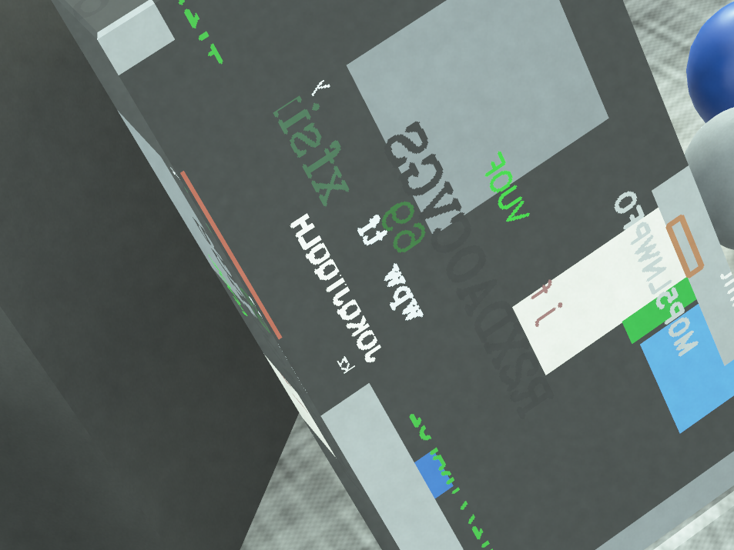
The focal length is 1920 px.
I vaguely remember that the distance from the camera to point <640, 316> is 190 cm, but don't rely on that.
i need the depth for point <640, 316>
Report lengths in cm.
Maybe 42.3 cm.
